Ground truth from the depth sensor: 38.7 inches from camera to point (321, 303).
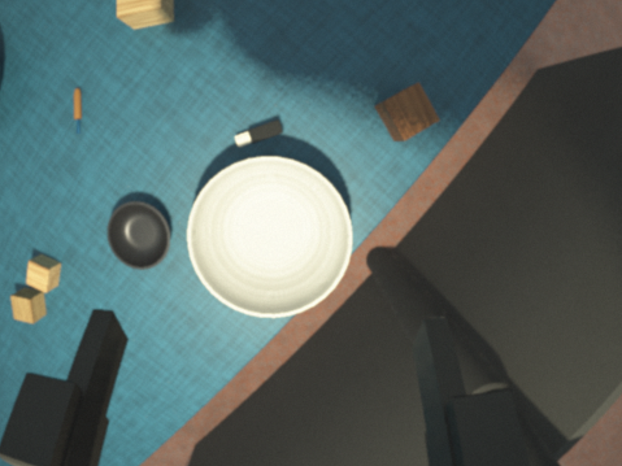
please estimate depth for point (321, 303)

The distance from the camera to point (321, 303) is 38.7 inches.

